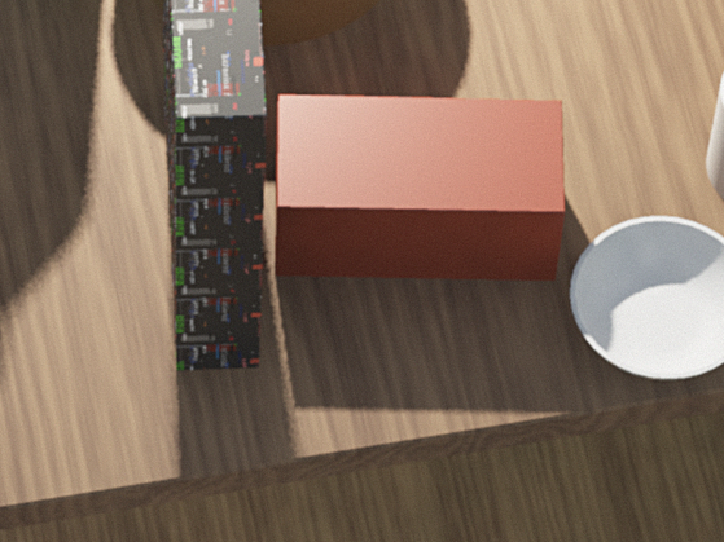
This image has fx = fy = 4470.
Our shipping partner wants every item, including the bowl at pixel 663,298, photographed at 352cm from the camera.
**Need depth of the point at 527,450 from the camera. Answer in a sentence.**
The camera is 356cm from the point at 527,450.

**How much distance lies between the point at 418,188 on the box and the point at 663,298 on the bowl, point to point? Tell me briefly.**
Roughly 18cm in a straight line.

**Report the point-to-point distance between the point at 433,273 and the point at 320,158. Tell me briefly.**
Estimated: 11cm.

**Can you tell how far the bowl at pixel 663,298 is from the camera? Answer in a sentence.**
The depth is 285cm.

